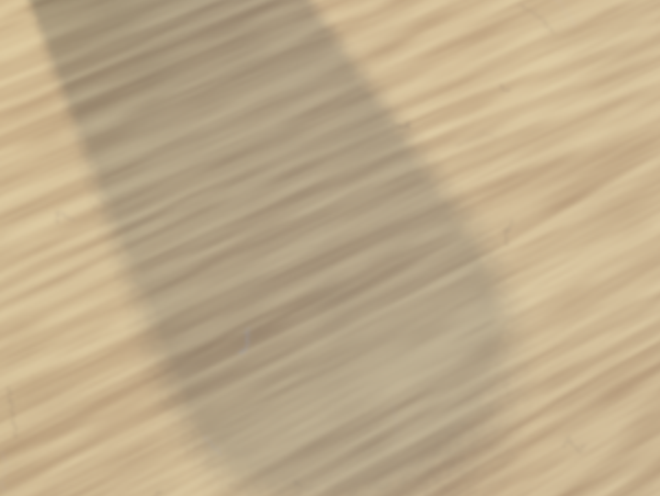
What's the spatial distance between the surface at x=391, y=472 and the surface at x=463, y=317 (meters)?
0.043m
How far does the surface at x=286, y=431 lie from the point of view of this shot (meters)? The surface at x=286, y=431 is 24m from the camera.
24m can't be right. It looks like about 0.298m.
